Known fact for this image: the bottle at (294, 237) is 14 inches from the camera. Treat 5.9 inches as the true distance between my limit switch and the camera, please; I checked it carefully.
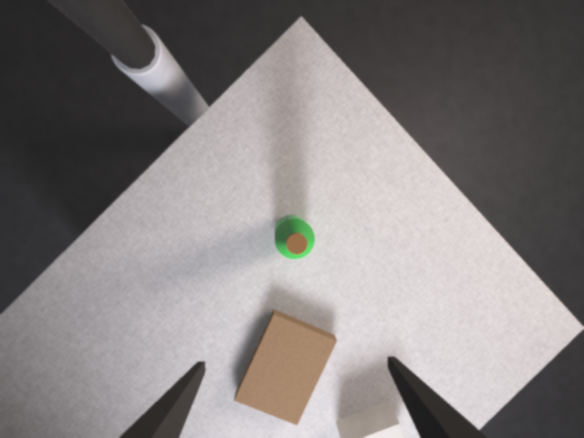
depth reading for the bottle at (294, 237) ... 14 inches
